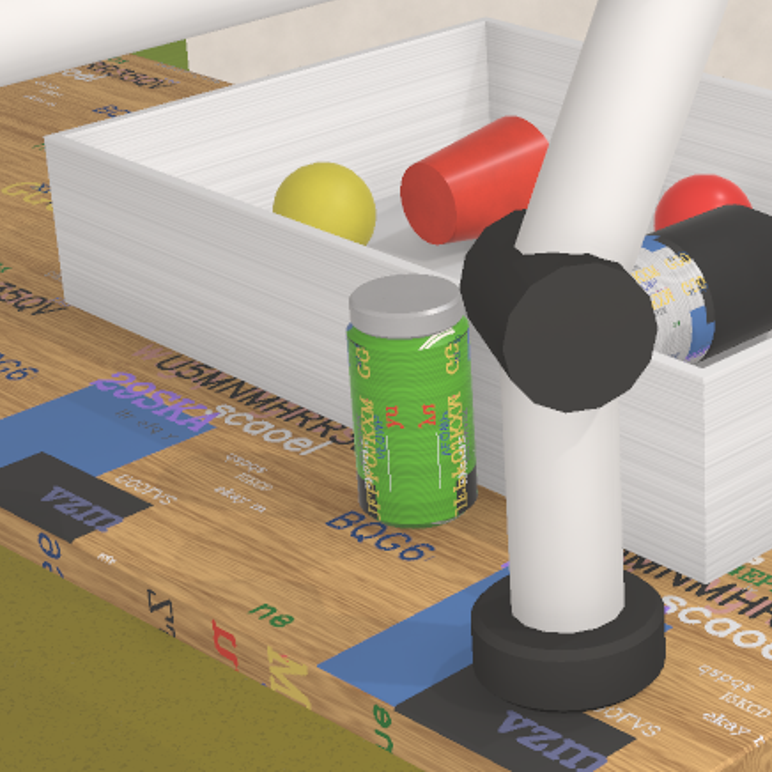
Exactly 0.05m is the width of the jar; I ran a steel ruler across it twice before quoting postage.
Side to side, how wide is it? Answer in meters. 0.05m.
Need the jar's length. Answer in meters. 0.11m.
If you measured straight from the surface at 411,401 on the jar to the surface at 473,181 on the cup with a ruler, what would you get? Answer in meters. 0.32m.
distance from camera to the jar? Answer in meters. 0.97m.
